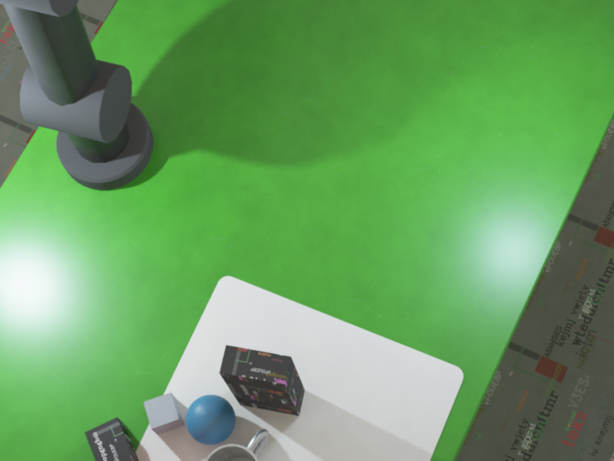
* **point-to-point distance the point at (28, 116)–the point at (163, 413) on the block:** 1.4 ft
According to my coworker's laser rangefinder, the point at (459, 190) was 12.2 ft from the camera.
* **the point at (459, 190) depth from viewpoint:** 12.2 ft
